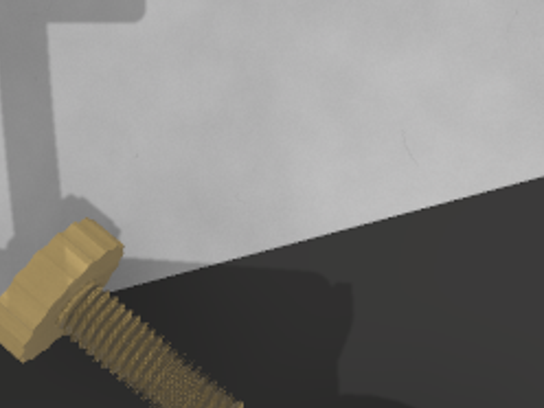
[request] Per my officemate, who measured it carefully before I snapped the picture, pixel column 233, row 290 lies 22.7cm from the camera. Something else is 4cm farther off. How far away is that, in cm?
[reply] It works out to 26.7cm.
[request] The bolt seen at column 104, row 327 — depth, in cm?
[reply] 19.9cm.
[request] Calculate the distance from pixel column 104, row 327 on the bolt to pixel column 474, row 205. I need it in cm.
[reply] It comes to 12.4cm.
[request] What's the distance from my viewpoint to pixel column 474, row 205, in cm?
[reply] 21.6cm from the camera.
